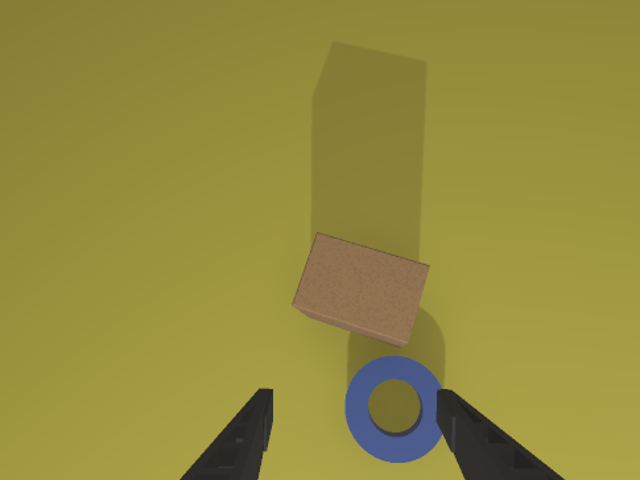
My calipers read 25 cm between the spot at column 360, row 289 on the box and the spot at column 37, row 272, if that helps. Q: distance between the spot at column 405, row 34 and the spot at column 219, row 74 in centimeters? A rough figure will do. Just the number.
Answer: 15
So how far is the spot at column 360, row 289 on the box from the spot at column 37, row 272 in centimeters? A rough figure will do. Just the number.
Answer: 25
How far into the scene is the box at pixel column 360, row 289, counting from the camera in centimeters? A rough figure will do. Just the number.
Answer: 24
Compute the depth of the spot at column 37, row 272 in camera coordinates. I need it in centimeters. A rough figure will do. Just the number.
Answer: 34
